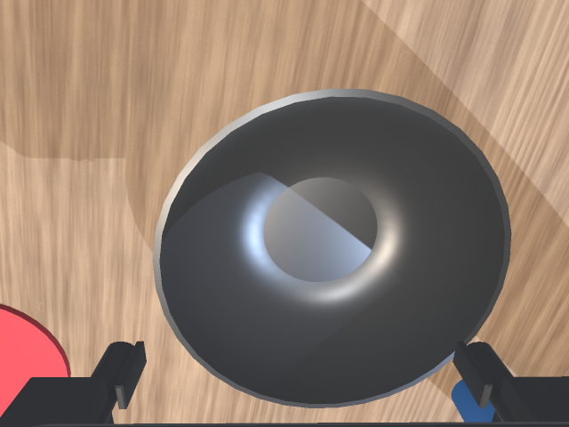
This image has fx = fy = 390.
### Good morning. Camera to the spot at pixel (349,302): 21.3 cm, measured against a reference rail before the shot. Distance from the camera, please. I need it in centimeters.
21.3 cm

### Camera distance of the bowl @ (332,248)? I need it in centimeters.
~20.5 cm

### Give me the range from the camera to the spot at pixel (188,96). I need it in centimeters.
~17.8 cm

